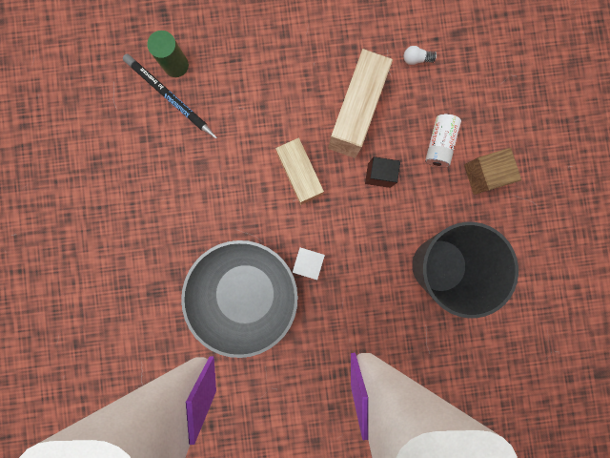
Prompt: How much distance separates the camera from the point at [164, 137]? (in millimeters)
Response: Roughly 406 millimetres.

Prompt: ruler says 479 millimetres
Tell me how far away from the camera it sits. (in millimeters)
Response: The answer is 479 millimetres.

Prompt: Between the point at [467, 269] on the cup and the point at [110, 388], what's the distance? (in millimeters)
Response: Straight line: 475 millimetres.

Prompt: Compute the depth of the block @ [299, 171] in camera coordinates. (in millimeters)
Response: The camera is 448 millimetres from the block @ [299, 171].

